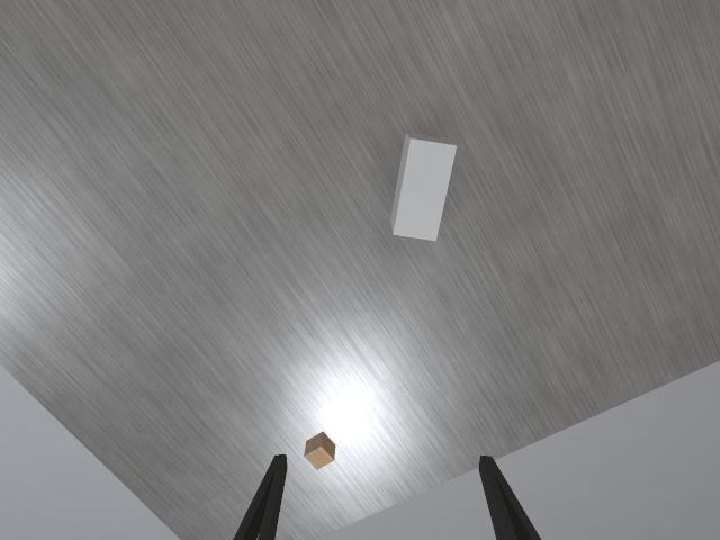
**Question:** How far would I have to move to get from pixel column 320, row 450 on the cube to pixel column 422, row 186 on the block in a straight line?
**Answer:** around 30.5cm

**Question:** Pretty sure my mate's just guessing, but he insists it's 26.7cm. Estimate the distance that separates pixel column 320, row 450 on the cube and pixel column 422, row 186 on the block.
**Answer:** around 30.5cm

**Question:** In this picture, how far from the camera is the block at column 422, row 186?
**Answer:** around 38.2cm

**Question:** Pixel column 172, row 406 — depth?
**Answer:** around 52.2cm

